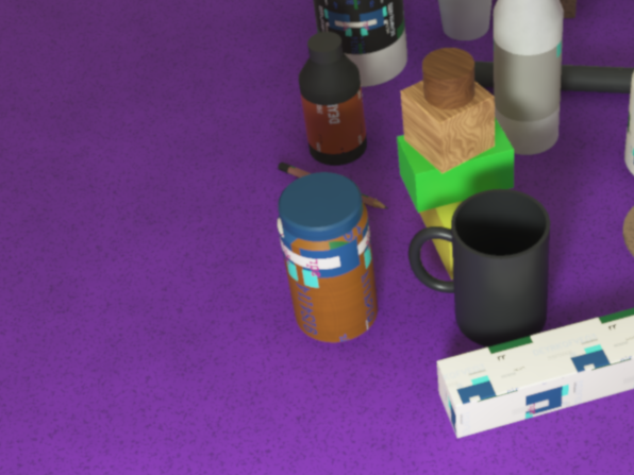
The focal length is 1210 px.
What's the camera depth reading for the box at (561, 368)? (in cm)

89.1

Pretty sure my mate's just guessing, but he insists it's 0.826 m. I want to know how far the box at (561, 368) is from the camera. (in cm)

89.1

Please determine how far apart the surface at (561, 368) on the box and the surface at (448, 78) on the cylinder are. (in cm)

23.6

